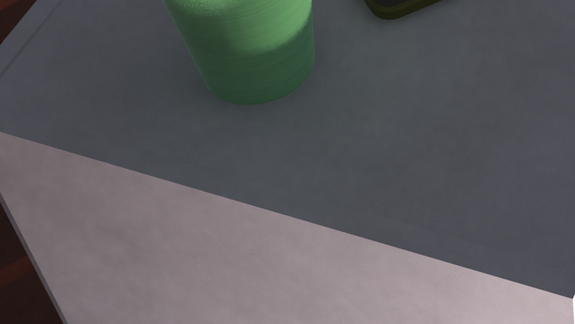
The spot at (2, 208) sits 91 inches from the camera.
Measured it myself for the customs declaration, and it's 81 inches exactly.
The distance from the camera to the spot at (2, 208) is 81 inches.
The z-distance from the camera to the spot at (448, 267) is 20 inches.
